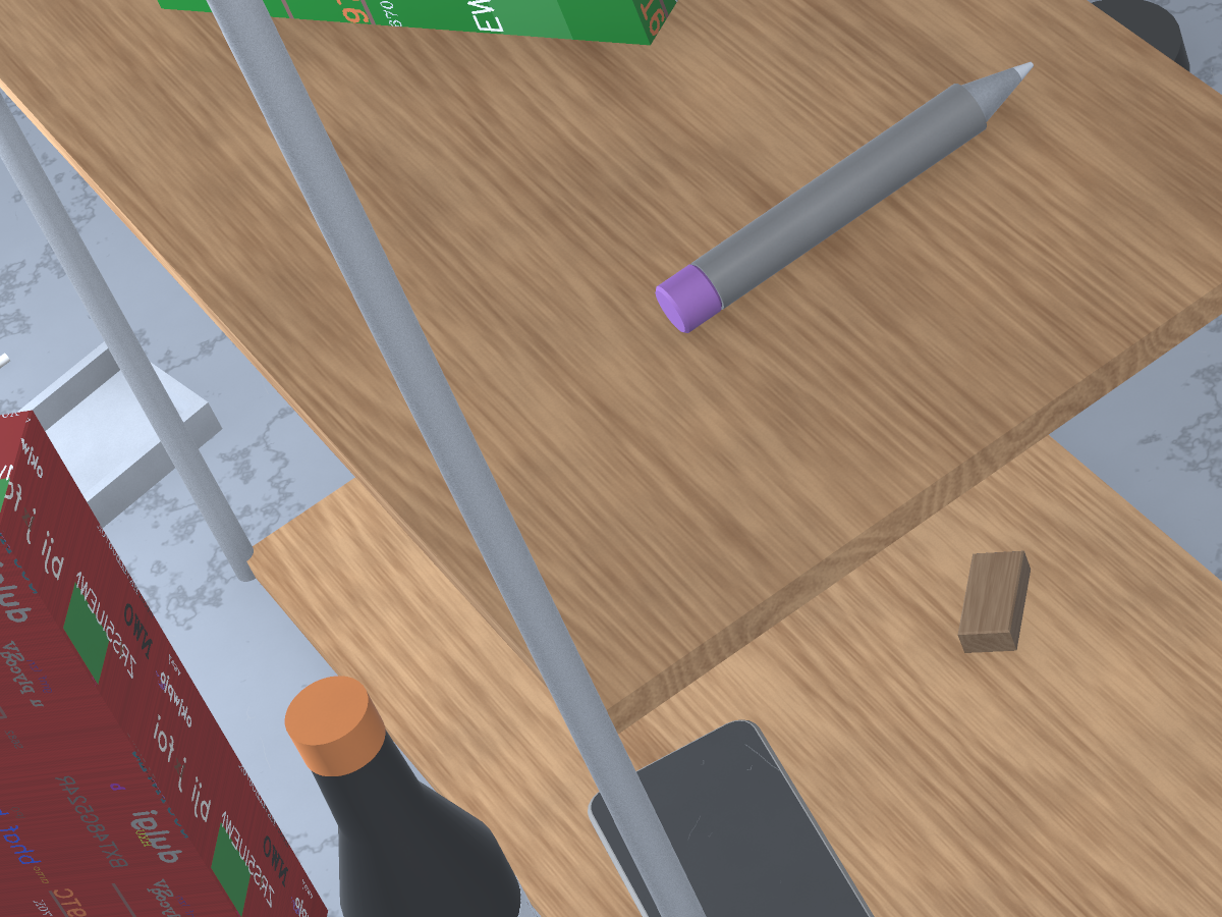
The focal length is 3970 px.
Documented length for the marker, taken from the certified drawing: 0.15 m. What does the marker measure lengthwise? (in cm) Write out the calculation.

Real span ≈ 15.0 cm (your figure)
No estimate is needed, so the answer is 15.0 cm.
